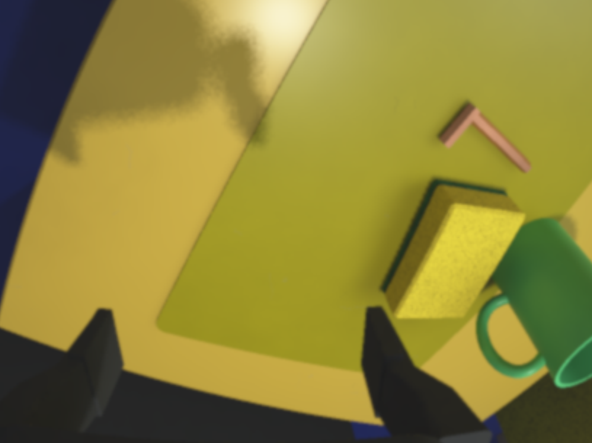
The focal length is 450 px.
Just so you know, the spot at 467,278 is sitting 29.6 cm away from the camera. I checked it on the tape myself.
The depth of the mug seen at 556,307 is 26.7 cm.
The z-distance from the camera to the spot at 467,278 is 29.6 cm.
